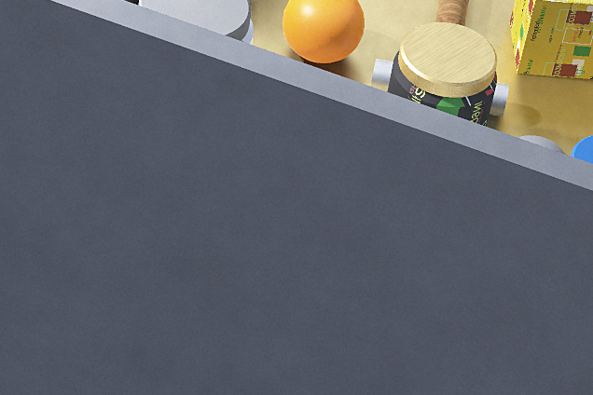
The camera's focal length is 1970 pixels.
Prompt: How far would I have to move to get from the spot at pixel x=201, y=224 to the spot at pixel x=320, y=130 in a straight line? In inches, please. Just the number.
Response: 4.7

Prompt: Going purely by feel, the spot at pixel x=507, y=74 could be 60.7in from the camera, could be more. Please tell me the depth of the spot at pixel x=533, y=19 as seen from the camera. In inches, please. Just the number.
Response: 63.2

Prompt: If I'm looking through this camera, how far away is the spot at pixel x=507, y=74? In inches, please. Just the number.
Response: 64.8

